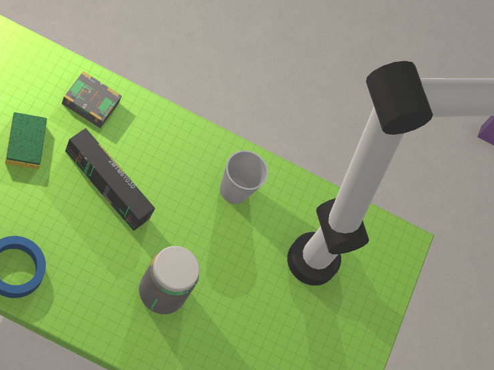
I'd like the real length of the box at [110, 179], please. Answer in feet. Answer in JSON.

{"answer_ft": 0.7}

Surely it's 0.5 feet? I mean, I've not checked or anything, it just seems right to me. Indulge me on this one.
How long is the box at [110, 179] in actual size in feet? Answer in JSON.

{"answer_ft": 0.7}

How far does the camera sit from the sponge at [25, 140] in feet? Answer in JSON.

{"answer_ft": 8}

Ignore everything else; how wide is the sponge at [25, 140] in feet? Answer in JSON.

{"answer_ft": 0.2}

